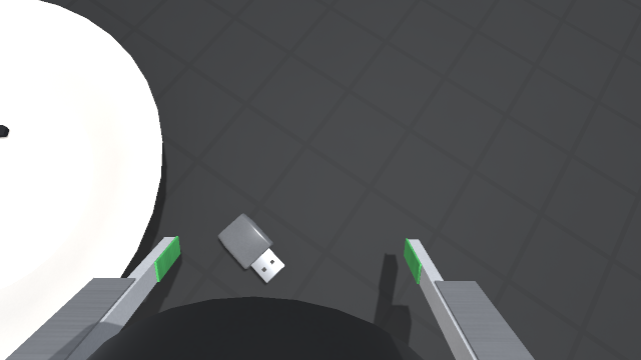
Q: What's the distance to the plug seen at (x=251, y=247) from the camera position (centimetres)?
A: 16
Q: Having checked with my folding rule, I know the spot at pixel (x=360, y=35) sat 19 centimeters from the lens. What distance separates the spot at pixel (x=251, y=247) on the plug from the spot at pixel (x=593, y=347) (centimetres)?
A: 16
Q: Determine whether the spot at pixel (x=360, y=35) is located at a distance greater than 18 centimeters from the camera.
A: yes
